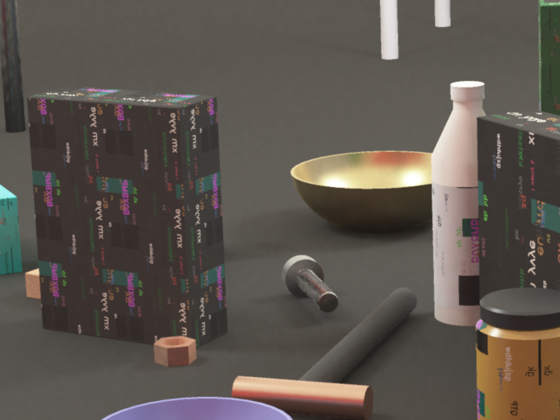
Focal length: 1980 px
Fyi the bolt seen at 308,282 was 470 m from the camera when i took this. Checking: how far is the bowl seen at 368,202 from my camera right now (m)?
2.08 m
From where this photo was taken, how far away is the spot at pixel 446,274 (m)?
1.79 m
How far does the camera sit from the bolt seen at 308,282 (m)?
It looks closer to 1.86 m, so I'd double-check that 470 m.
